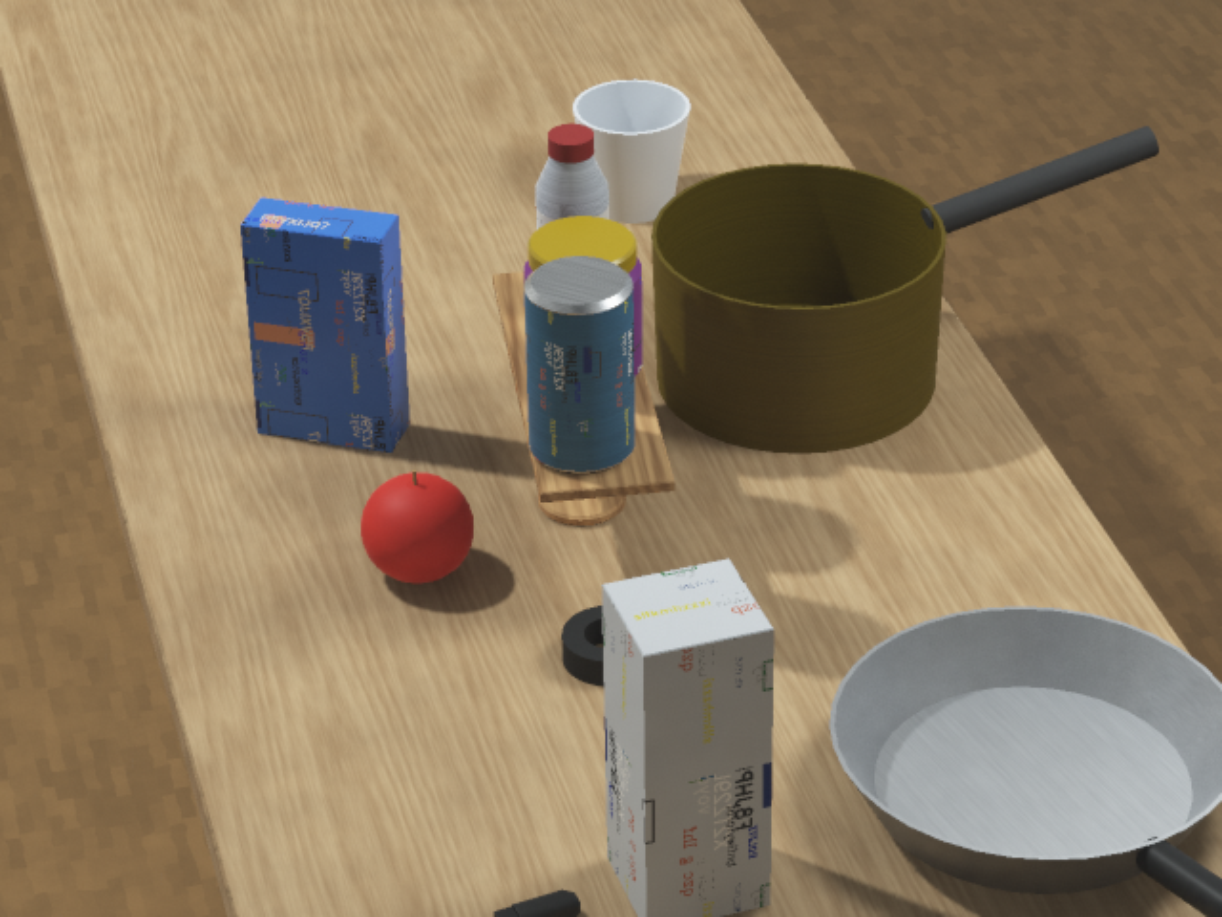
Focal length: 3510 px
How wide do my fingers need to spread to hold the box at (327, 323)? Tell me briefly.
Something like 0.3 feet.

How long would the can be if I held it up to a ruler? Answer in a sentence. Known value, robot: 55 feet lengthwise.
I think there's been a mix-up: it looks like 0.4 feet, not 55 feet.

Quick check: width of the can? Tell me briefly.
0.2 feet wide.

